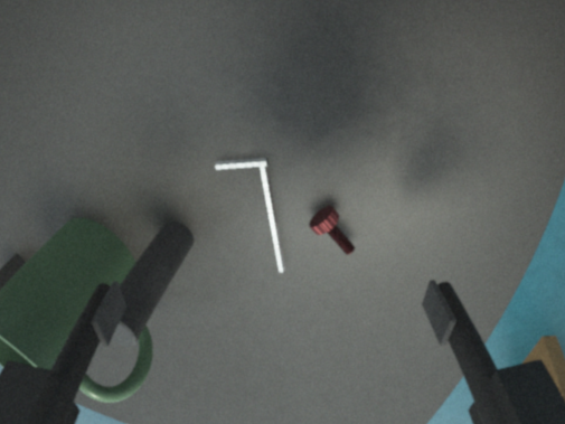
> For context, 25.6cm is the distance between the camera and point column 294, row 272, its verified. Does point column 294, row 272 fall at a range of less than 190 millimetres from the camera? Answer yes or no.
no
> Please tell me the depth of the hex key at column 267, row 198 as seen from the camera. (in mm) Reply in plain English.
The camera is 220 millimetres from the hex key at column 267, row 198.
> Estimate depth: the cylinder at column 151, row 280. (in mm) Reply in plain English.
That's 200 millimetres.
